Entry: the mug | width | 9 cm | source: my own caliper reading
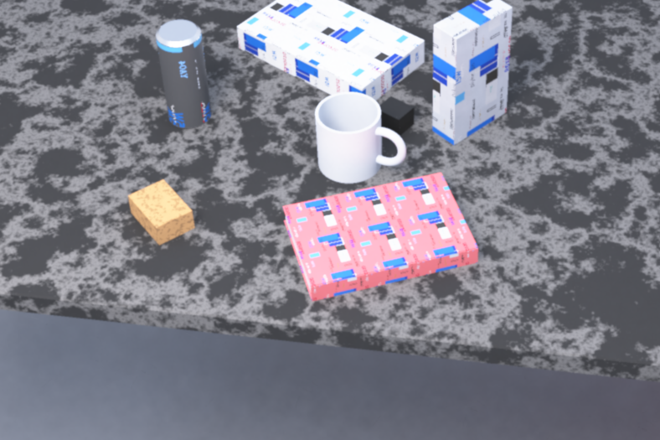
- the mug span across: 9 cm.
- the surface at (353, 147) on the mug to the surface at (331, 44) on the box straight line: 24 cm.
